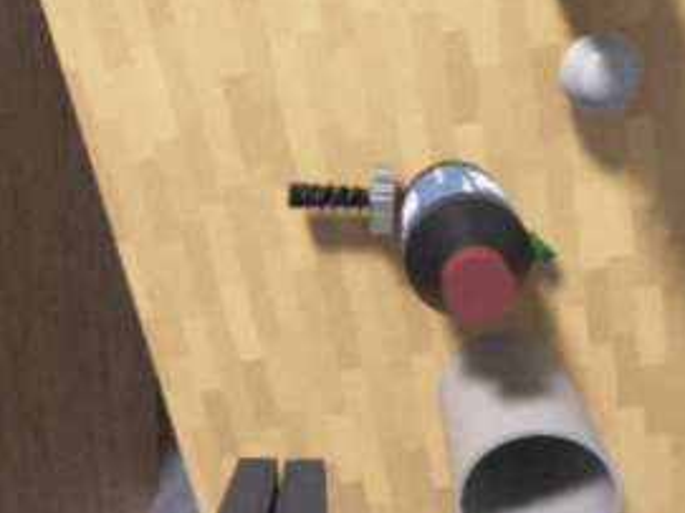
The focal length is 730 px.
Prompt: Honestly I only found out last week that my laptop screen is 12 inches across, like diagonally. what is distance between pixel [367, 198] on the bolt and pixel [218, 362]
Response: approx. 5.9 inches

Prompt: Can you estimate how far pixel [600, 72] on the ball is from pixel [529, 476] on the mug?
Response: approx. 9.1 inches

